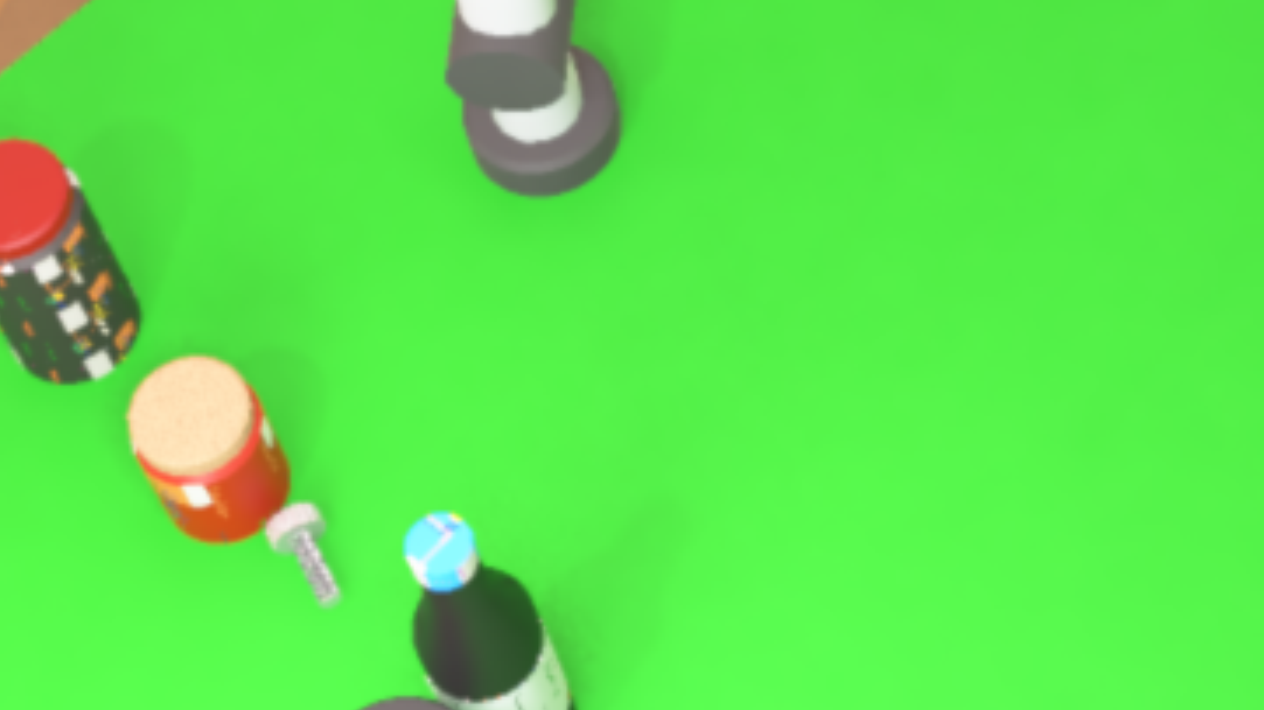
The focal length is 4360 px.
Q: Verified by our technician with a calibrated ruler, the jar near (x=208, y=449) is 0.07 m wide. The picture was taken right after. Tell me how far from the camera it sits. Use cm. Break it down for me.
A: Real span = 7.0 cm (from the question)
Opposite edges: (151, 479), (267, 421)
Span in the image = √((267 − 151)² + (479 − 421)²) = 130 px
Distance from the camera = focal length × real span / span in the image = 4360 × 7.0 / 130 = 234.8 cm
